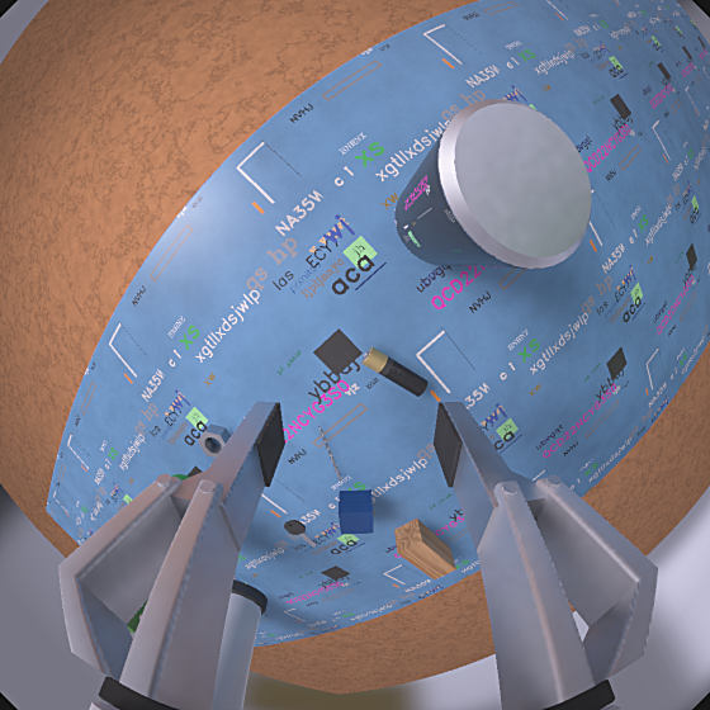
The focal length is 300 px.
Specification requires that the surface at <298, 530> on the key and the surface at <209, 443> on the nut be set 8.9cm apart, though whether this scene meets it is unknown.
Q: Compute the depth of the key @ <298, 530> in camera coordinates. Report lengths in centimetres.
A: approx. 27.5cm
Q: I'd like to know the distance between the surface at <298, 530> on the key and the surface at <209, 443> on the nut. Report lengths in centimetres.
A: approx. 12.9cm
